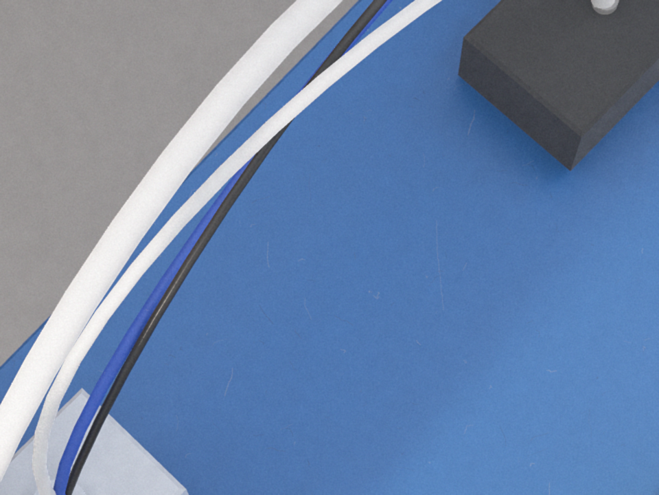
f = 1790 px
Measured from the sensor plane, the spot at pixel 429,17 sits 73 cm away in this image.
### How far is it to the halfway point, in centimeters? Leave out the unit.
36.5

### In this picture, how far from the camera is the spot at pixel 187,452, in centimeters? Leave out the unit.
67.4

